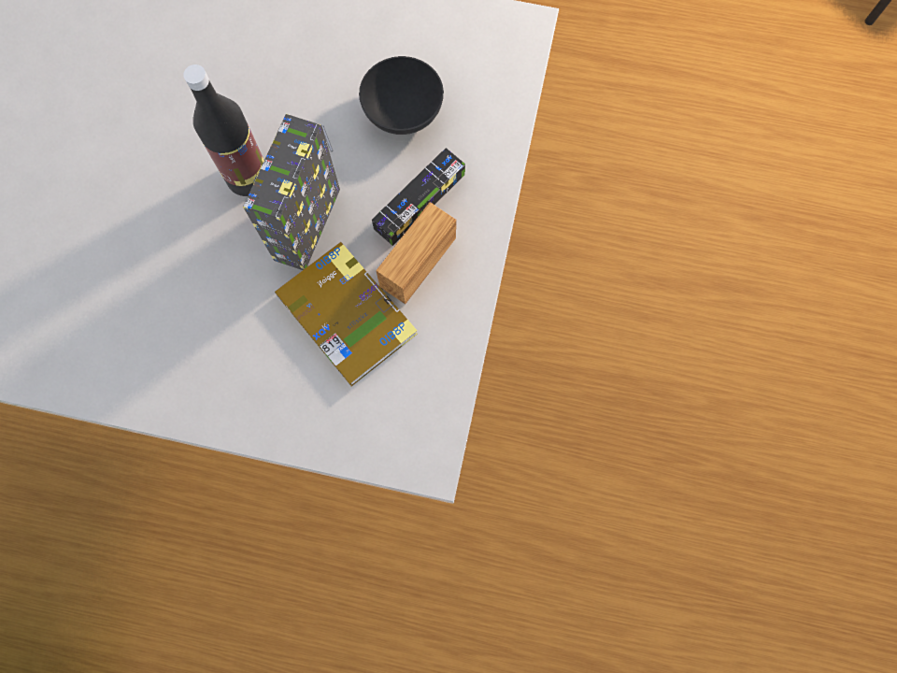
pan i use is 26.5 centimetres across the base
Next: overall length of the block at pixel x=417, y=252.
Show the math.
Distance from the camera ≈ 127.0 cm
Edges: (387, 291), (447, 213)
Size in the image = √((447 − 387)² + (291 − 213)²) = 98 px
Focal length ≈ 790 px
Real size = distance from the camera × size in the image ÷ focal length = 127.0 × 98 ÷ 790 = 15.8 cm
